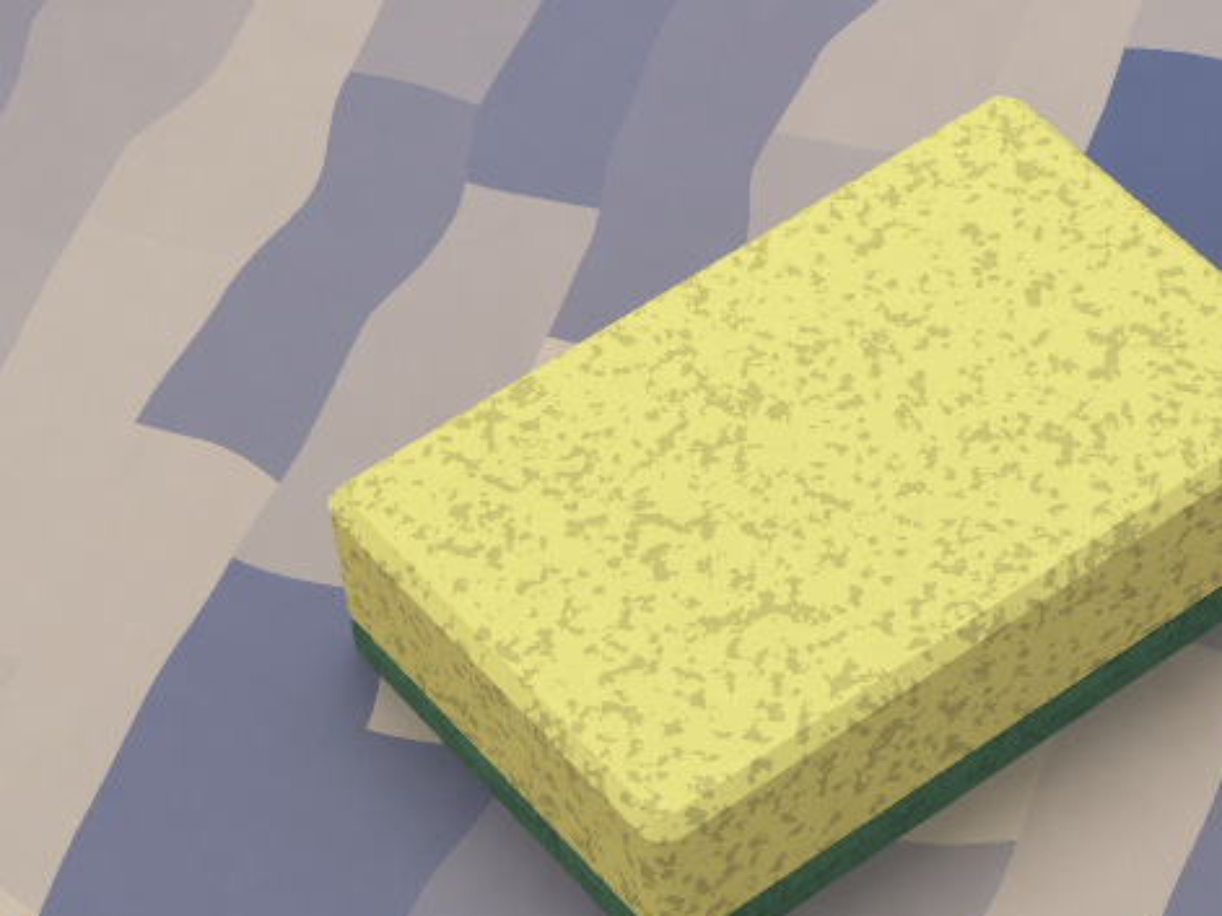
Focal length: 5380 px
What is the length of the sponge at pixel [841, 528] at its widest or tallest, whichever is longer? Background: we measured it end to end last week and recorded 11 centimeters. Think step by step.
Physical size: about 11.0 cm (your figure)
So the length is 11.0 cm.
